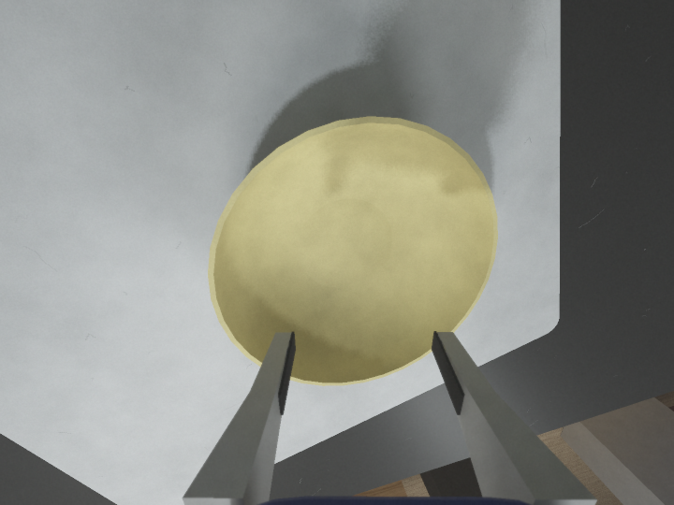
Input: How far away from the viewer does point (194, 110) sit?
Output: Approximately 17.7cm.
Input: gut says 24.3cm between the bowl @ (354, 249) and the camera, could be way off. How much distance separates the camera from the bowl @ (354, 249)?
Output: Around 23.6cm.
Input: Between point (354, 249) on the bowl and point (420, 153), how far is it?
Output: The distance is about 8.4cm.
